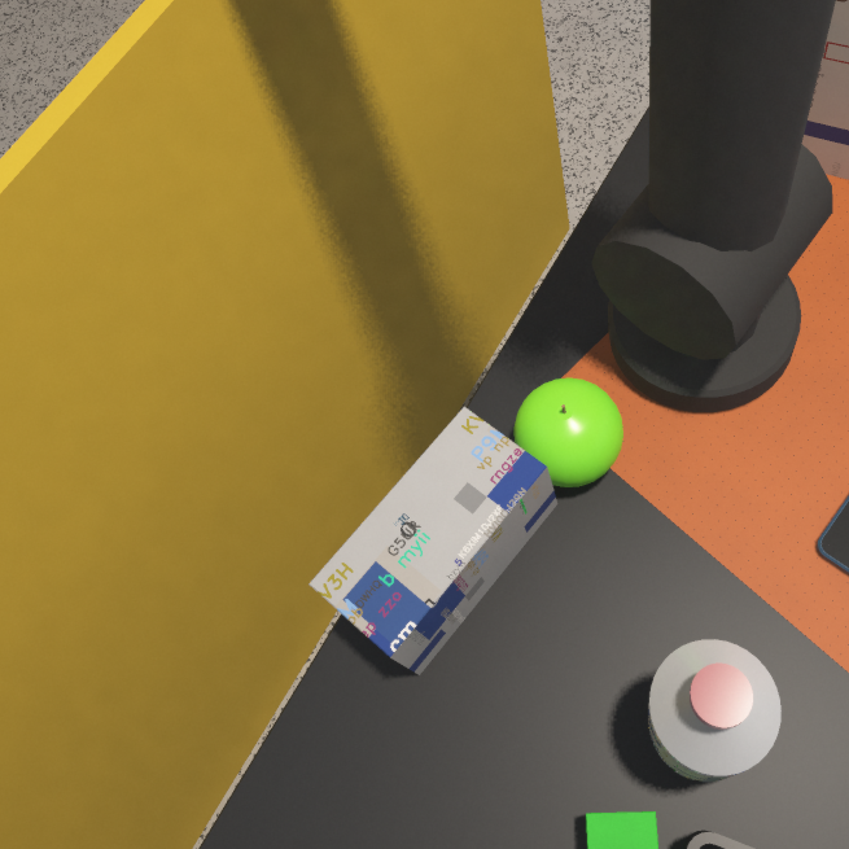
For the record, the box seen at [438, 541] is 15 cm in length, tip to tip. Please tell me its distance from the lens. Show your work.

Real size ~ 15.0 cm, as given
Opposite edges: (361, 632), (522, 448)
Size in pixels = sqrt((522 - 361)**2 + (632 - 448)**2) = 244 px
Focal length ~ 890 px
Distance = focal length * real size / size in pixels = 890 * 15.0 / 244 = 54.7 cm
